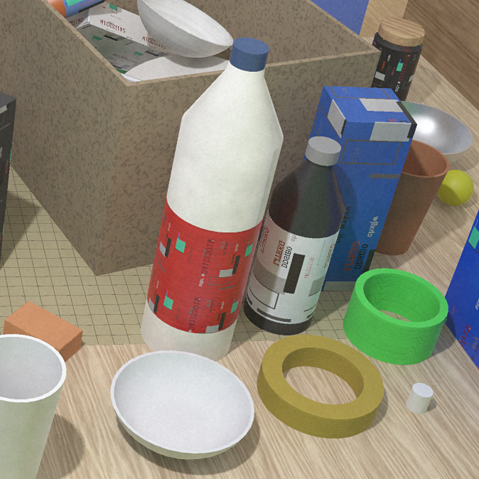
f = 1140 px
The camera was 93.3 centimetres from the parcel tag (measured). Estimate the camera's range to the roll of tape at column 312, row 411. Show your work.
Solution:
Real size ≈ 11.0 cm
Edges: (260, 367), (379, 406)
Size in pixels = √((379 - 260)² + (406 - 367)²) = 125 px
Depth = focal length × real size / size in pixels = 1140 × 11.0 / 125 = 100.3 cm
